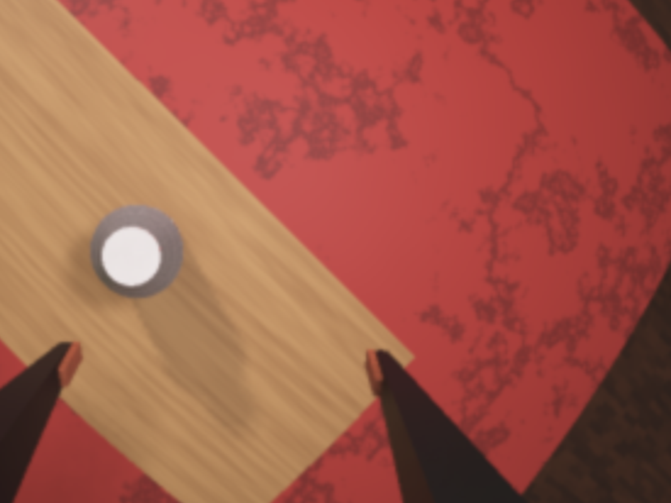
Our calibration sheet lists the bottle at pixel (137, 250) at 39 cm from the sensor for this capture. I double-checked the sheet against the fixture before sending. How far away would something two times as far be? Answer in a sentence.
That would be 78 cm.

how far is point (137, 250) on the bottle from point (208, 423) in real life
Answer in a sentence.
I get 27.6 cm.

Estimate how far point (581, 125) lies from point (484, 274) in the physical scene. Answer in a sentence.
I get 23.1 cm.

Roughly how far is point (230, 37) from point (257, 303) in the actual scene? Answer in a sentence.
It comes to 27.7 cm.

